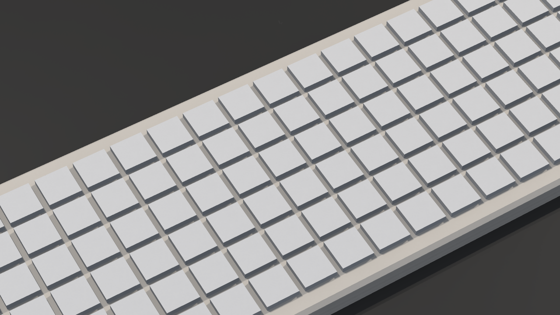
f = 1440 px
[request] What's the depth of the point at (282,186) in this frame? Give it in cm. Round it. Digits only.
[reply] 65
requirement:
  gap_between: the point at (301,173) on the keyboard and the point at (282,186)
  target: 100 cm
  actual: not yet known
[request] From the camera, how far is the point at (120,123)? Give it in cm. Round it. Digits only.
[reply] 69
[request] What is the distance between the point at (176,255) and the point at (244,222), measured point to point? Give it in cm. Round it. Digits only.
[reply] 3
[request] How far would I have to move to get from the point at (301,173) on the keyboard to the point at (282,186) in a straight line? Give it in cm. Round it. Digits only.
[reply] 1
